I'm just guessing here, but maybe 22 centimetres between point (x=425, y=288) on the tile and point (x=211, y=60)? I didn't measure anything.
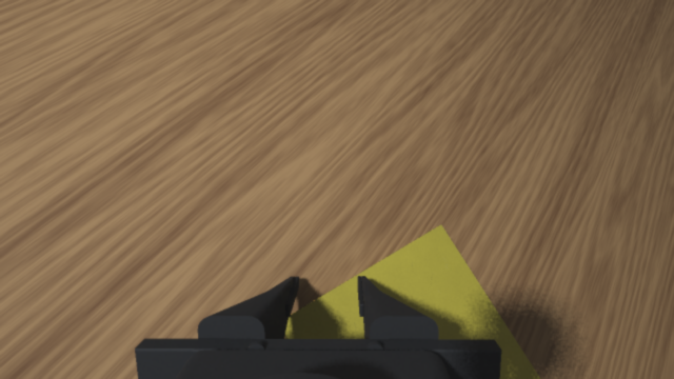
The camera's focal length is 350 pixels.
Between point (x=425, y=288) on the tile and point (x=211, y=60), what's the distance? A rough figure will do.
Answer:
Approximately 18 centimetres.
